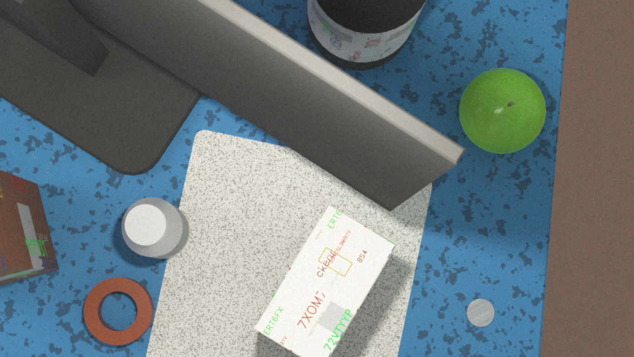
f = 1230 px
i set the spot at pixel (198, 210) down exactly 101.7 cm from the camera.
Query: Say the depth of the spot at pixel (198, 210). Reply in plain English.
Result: The camera sees the spot at pixel (198, 210) at a depth of 101.7 cm.
